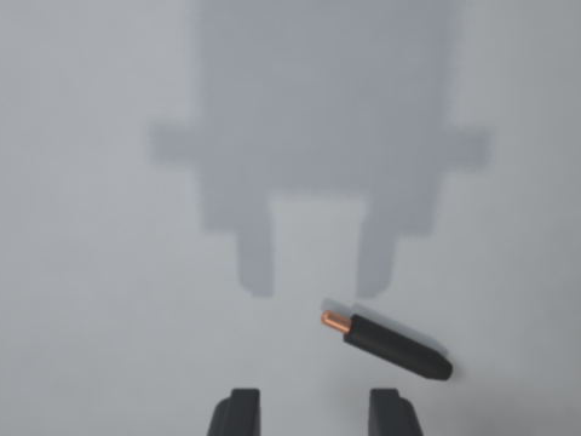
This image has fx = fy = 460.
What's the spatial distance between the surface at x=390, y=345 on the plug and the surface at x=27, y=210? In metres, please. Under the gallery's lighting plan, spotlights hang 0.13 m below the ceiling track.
The surface at x=390, y=345 on the plug and the surface at x=27, y=210 are 0.13 m apart.
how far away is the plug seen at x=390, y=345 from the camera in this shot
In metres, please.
Seen from the camera, the plug seen at x=390, y=345 lies at a depth of 0.16 m.
